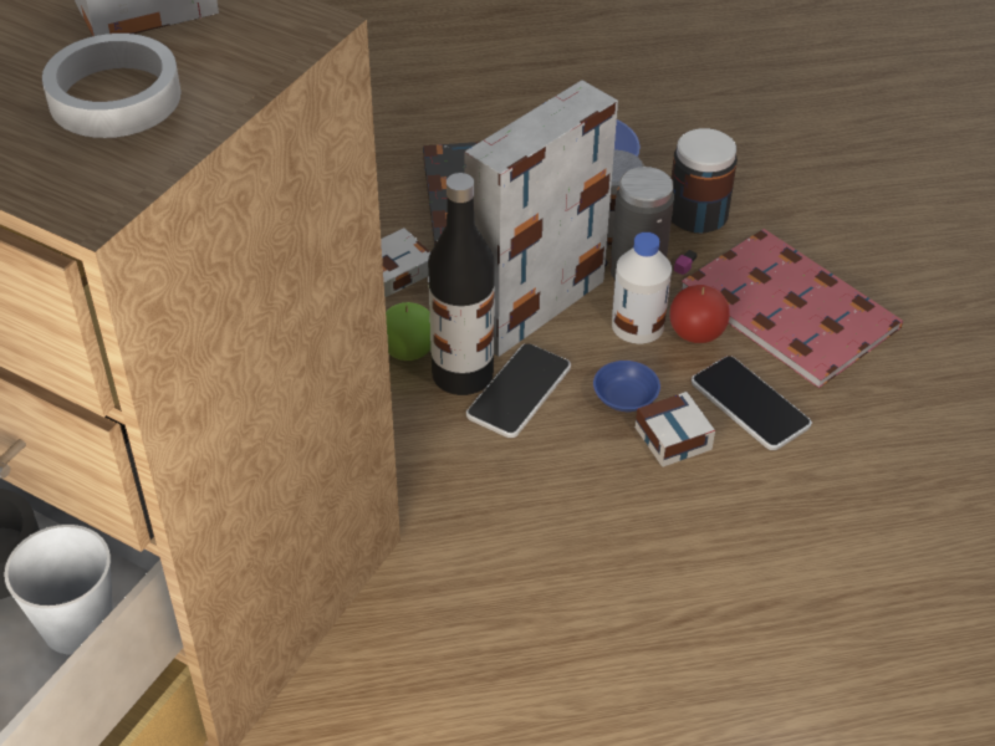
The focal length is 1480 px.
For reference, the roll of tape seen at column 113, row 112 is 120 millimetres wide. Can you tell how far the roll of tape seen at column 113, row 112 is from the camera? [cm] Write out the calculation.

True size ≈ 12.0 cm (given)
Opposite edges: (46, 96), (177, 74)
Size in pixels = sqrt((177 - 46)^2 + (96 - 74)^2) = 133 px
Depth = focal length * true size / size in pixels = 1480 * 12.0 / 133 = 133.5 cm
